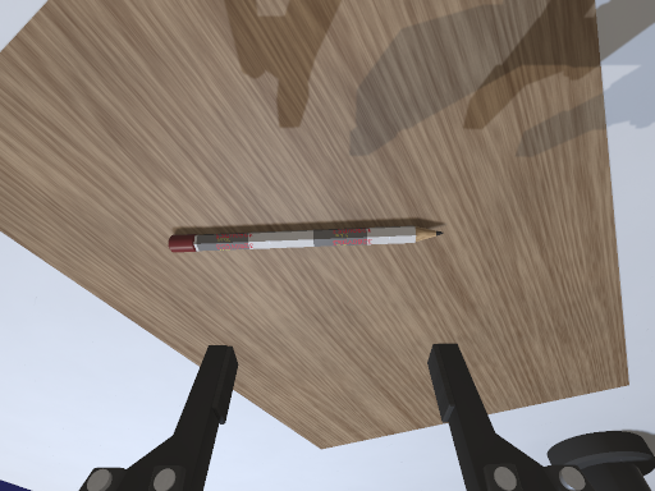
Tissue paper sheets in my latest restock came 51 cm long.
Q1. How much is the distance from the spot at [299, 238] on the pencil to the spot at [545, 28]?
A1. 13.2 cm

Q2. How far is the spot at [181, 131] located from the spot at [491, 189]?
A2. 14.8 cm

